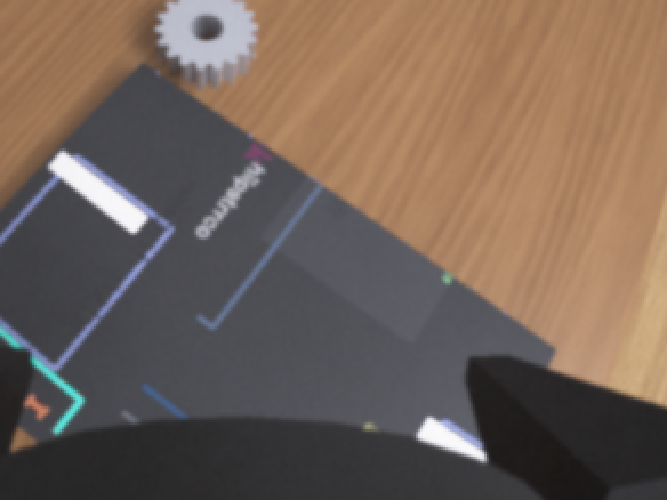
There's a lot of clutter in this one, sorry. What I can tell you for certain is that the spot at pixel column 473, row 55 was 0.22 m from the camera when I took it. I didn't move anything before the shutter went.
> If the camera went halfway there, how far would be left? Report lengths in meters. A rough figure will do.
Going by the figure you gave, it's 0.11 m.
